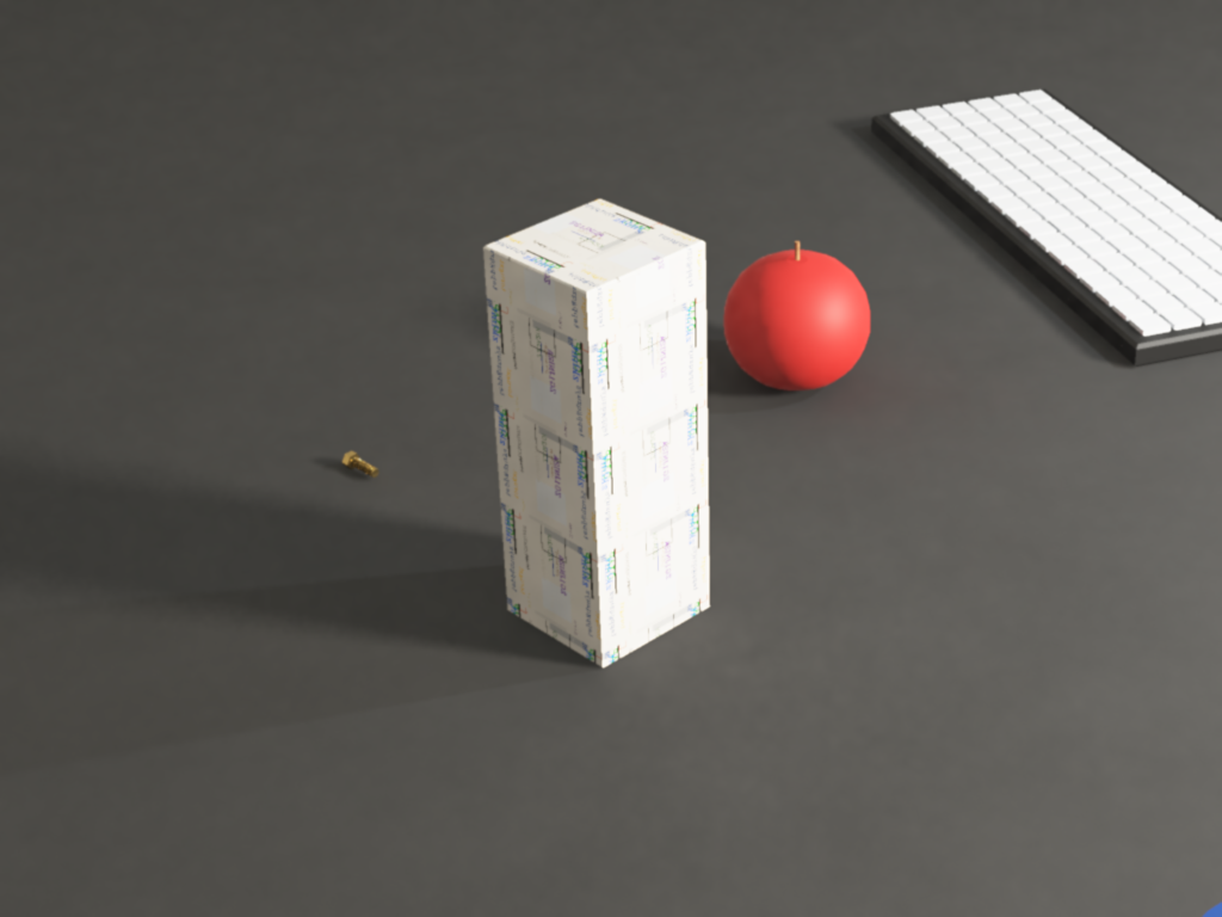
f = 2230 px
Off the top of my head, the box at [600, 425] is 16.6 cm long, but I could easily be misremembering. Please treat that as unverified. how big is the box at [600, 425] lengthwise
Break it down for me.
Distance from the camera ≈ 98.0 cm
Edge pixels: (591, 204), (621, 655)
Apparent span = √((621 - 591)² + (655 - 204)²) = 452 px
Actual span = distance from the camera · apparent span / focal length = 98.0 · 452 / 2230 = 19.9 cm
